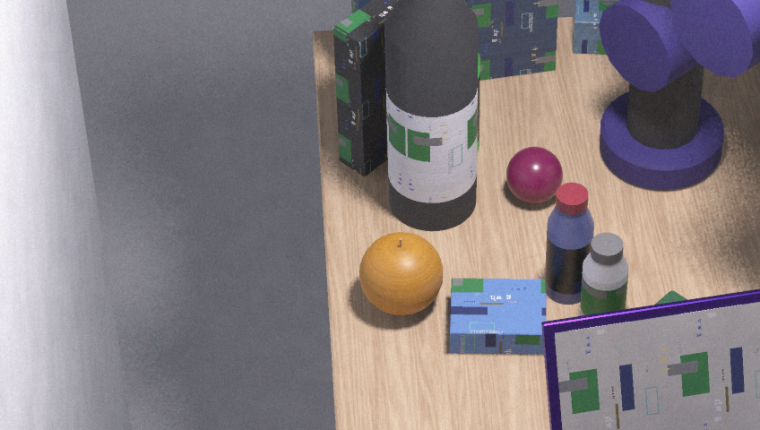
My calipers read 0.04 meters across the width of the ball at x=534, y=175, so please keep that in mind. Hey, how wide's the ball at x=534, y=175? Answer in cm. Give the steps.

True size ≈ 4.0 cm (your figure)
No estimate is needed, so the answer is 4.0 cm.
